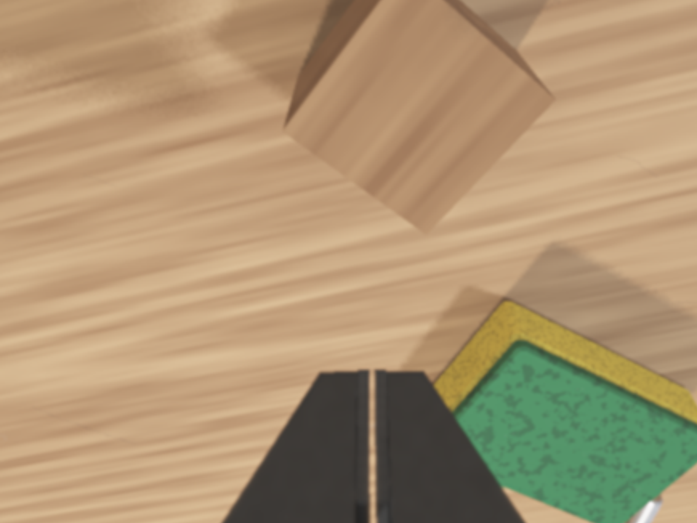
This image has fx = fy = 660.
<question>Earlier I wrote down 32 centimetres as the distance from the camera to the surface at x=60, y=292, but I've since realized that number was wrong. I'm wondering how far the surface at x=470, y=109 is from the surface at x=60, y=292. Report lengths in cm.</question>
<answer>16 centimetres.</answer>
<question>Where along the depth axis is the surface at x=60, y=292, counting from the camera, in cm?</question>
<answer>24 centimetres.</answer>
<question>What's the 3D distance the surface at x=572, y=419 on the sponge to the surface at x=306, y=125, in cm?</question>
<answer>14 centimetres.</answer>
